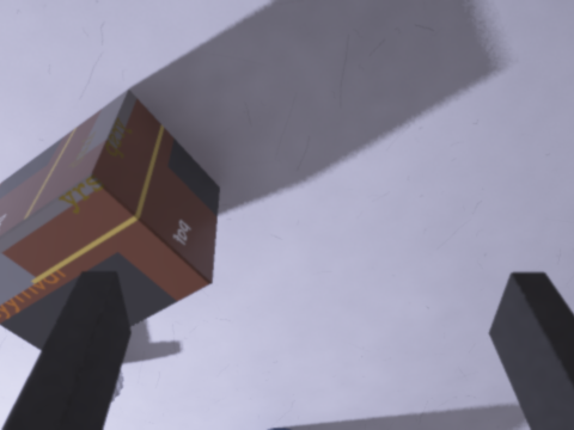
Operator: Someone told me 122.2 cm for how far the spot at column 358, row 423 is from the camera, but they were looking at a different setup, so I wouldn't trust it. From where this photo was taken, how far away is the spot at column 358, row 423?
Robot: 36 cm.
